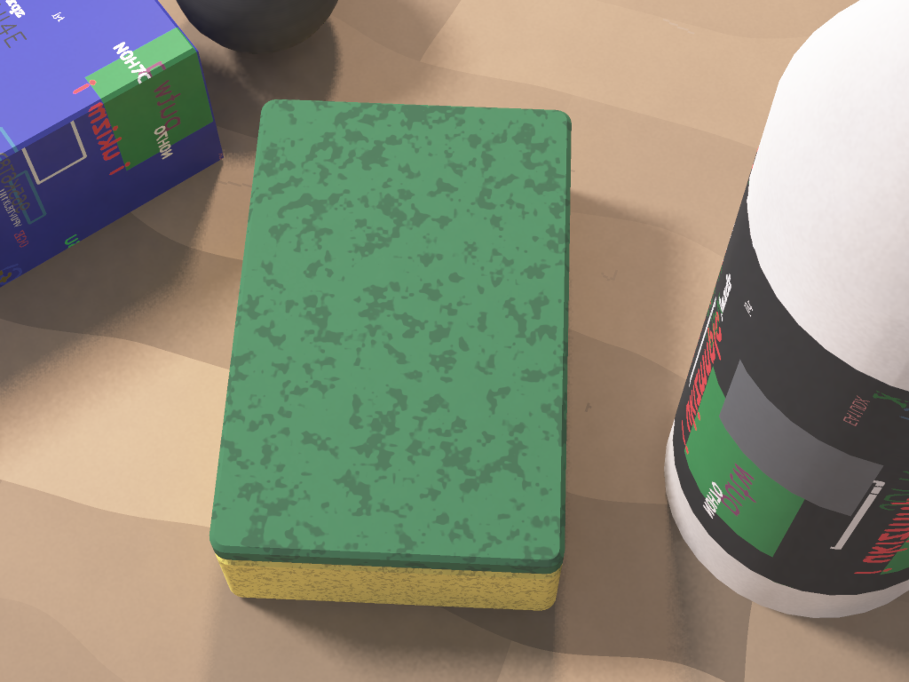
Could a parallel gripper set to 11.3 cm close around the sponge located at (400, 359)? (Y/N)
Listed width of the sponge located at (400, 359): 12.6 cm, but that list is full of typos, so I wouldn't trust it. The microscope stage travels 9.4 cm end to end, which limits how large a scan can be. Y
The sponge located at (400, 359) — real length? 10.2 cm
